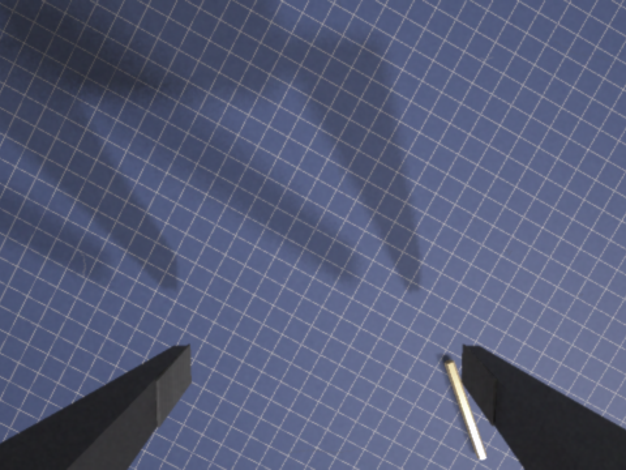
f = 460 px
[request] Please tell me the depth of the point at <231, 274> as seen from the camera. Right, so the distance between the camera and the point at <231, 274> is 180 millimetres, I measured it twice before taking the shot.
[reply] The answer is 180 millimetres.
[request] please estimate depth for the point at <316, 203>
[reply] That's 176 millimetres.
